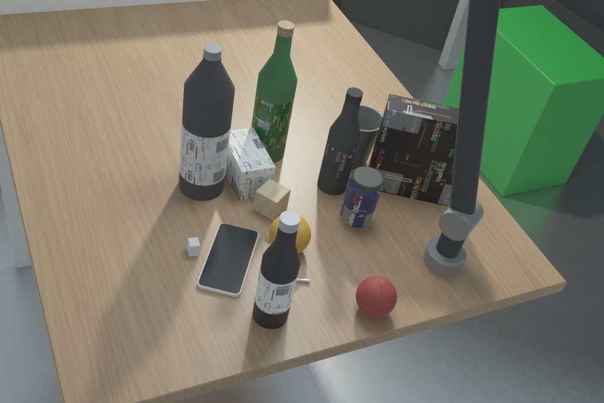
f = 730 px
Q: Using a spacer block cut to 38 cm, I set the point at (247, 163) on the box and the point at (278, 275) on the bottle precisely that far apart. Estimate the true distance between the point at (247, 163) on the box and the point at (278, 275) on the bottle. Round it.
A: 38 cm
